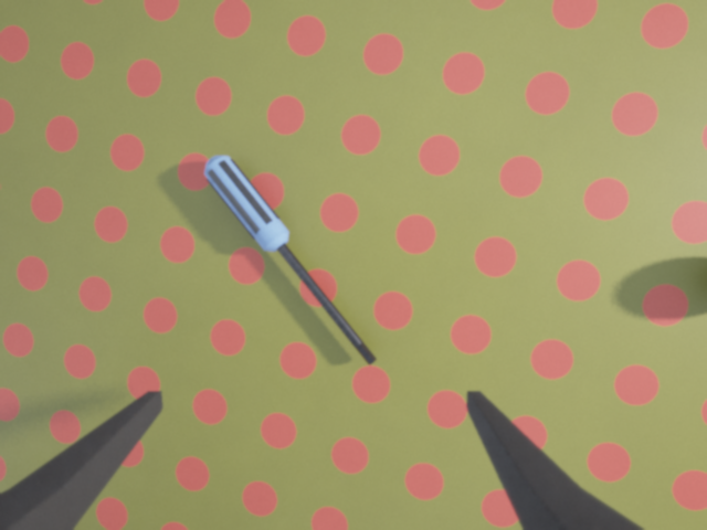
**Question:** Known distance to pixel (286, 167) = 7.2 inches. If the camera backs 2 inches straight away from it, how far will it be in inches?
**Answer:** Going by the figure you gave, it's 9.2 inches.

